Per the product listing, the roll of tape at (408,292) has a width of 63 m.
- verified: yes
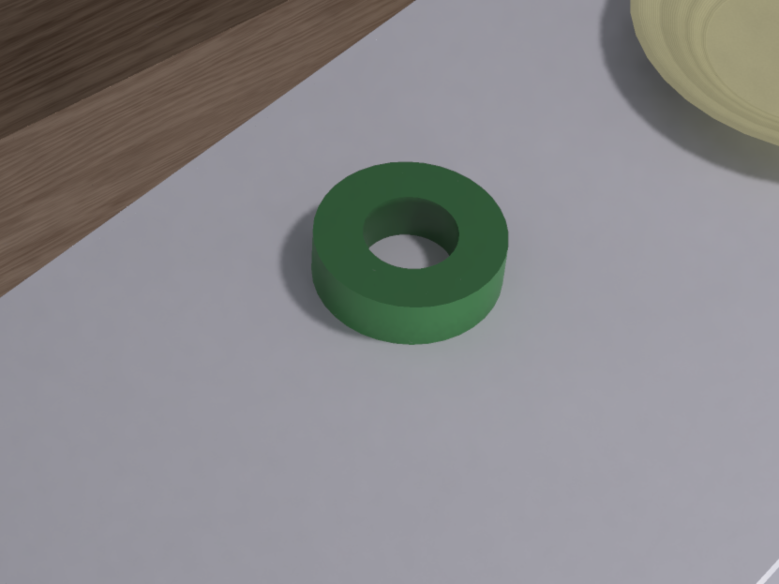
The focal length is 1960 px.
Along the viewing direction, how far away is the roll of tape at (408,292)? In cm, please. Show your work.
63 m can't be right, so I'll go by the picture.
Real size ≈ 6.3 cm
Opposite edges: (312, 245), (505, 261)
Apparent size = √((505 - 312)² + (261 - 245)²) = 194 px
Depth = focal length · real size / apparent size = 1960 · 6.3 / 194 = 63.6 cm
